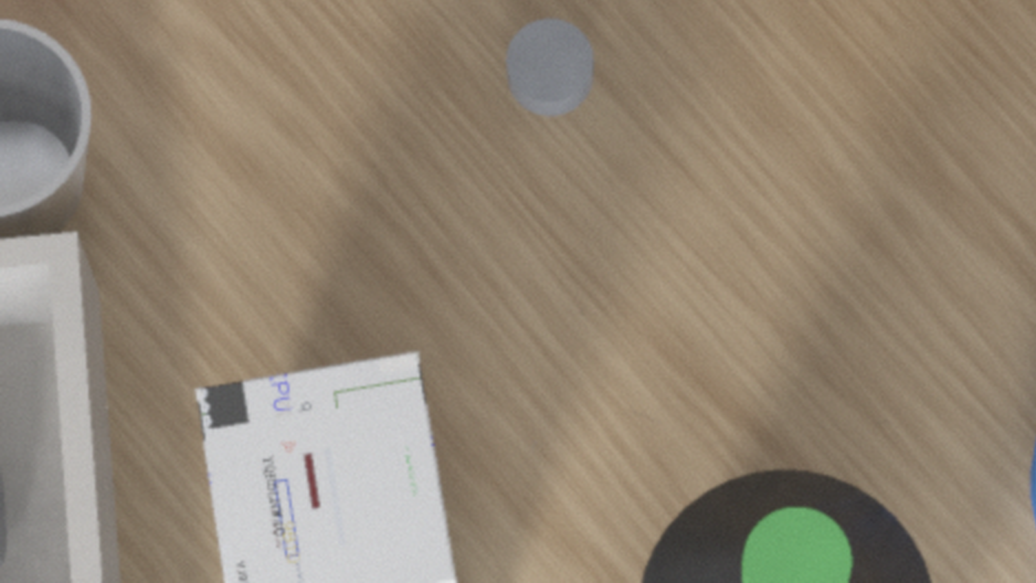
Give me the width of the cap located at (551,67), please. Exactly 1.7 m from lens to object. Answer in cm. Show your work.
Depth ≈ 170.0 cm (as stated)
Edge pixels: (506, 67), (593, 67)
Apparent size = 593 - 506 = 87 px
Focal length ≈ 4790 px
Real size = depth · apparent size / focal length = 170.0 · 87 / 4790 = 3.1 cm
